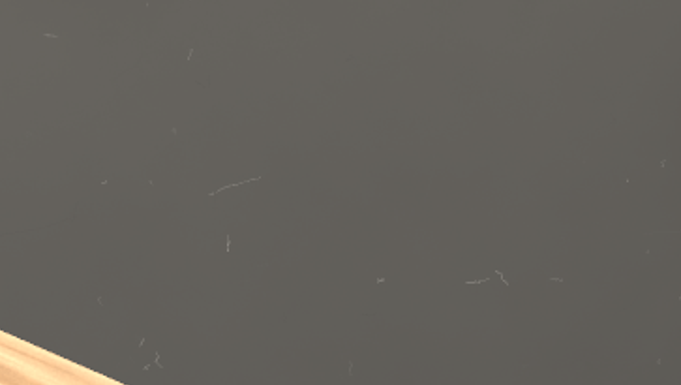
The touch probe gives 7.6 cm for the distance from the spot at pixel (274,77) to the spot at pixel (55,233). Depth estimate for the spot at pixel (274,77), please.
roughly 28.9 cm
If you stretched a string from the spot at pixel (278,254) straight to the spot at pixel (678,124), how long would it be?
roughly 11.7 cm
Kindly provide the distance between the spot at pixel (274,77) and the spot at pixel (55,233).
7.6 cm
